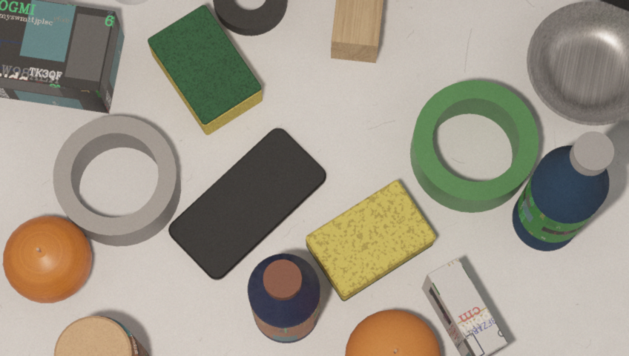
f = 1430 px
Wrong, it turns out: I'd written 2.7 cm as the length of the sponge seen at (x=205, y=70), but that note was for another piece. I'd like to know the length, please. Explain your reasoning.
Depth: about 129.0 cm
Opposite edges: (174, 22), (237, 117)
Span in pixels = sqrt((237 - 174)^2 + (117 - 22)^2) = 114 px
Actual span = depth * span in pixels / focal length = 129.0 * 114 / 1430 = 10.3 cm
